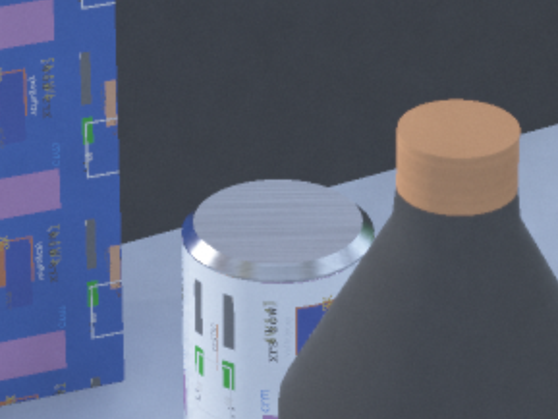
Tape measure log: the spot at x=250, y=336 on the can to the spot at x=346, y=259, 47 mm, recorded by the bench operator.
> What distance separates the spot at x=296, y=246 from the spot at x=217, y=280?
approx. 33 mm
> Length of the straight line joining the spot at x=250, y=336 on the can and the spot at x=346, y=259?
47 mm
